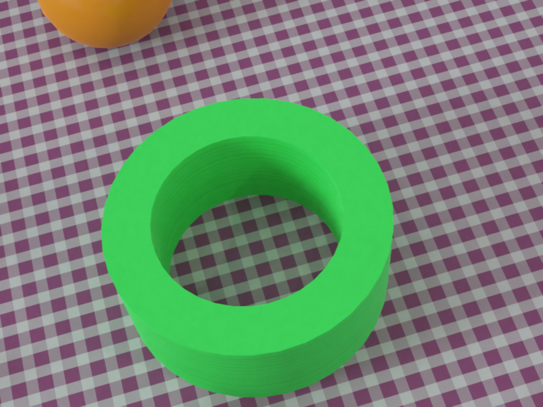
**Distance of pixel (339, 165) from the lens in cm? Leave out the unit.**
37.6

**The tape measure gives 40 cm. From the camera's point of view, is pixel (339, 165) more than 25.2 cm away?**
Yes.

